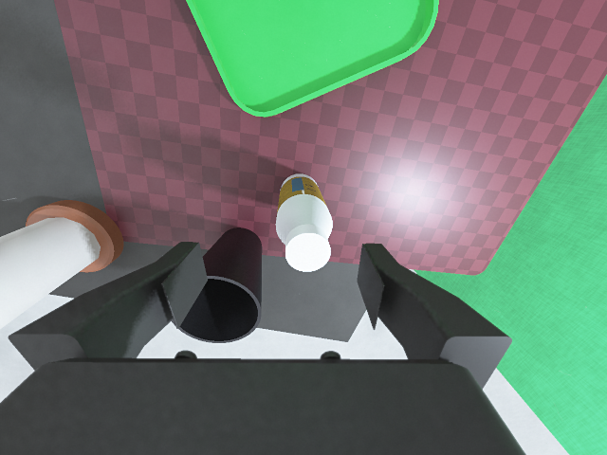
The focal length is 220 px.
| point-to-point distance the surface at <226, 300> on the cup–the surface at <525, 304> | 57 cm |
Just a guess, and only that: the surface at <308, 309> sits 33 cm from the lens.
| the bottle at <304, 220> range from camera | 15 cm |
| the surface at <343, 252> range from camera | 31 cm |
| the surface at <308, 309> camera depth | 35 cm |
